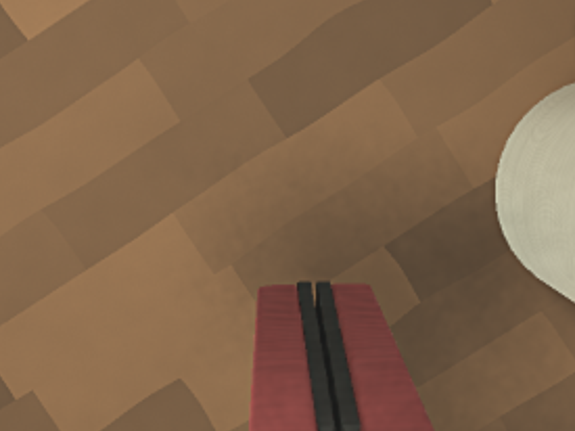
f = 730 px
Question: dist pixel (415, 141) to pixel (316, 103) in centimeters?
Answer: The direct distance between pixel (415, 141) and pixel (316, 103) works out to 3.5 centimeters.

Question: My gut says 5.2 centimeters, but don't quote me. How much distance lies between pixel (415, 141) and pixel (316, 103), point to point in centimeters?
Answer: Going straight from pixel (415, 141) to pixel (316, 103) covers 3.5 centimeters.

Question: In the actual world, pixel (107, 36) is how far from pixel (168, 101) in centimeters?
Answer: Going straight from pixel (107, 36) to pixel (168, 101) covers 2.8 centimeters.

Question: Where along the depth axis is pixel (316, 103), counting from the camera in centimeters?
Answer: The camera is separated from pixel (316, 103) by 23.7 centimeters.

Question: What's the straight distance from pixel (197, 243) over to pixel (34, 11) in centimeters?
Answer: Going straight from pixel (197, 243) to pixel (34, 11) covers 9.2 centimeters.

